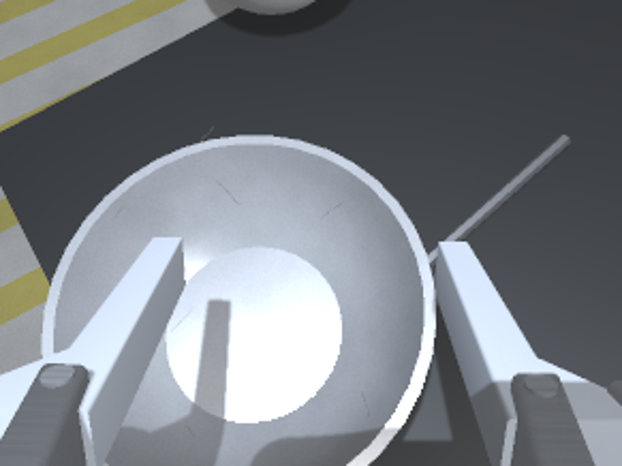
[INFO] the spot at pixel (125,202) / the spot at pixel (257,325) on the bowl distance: 55 millimetres.
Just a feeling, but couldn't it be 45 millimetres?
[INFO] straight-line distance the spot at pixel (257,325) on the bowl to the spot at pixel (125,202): 55 millimetres.
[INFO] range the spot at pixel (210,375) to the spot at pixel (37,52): 157 millimetres.
